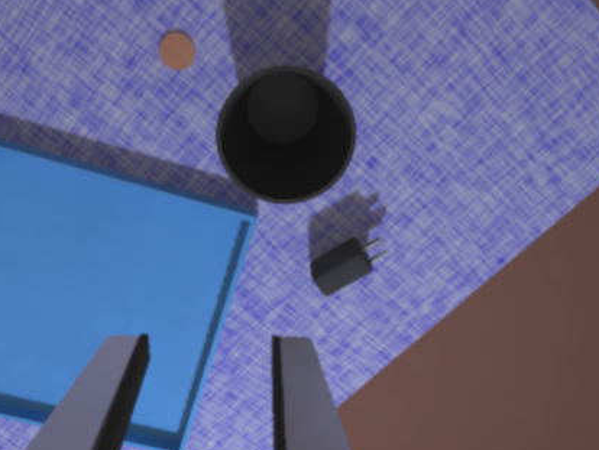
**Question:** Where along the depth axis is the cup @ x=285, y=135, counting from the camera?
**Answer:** Looks like 16.6 in.

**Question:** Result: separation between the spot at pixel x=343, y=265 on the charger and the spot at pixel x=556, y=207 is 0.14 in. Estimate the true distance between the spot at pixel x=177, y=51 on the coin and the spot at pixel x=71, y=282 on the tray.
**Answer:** Roughly 8.4 in.

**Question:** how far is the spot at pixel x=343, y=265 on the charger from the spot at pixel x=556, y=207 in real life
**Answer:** 0.14 in can't be right. It looks like about 7.1 in.

